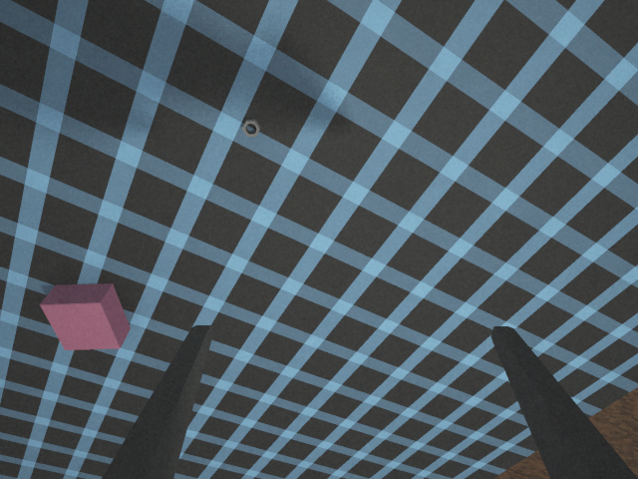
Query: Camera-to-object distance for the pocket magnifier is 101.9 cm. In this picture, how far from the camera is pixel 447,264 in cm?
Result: 31.7 cm
